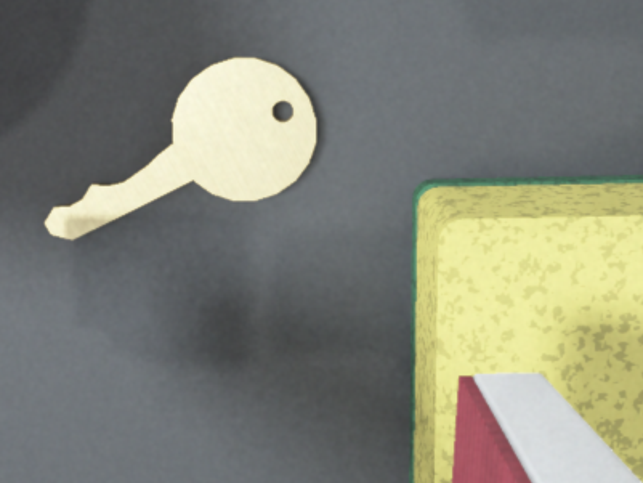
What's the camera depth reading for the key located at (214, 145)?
About 0.163 m.
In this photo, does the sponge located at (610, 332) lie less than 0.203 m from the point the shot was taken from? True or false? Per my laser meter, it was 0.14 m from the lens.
True.
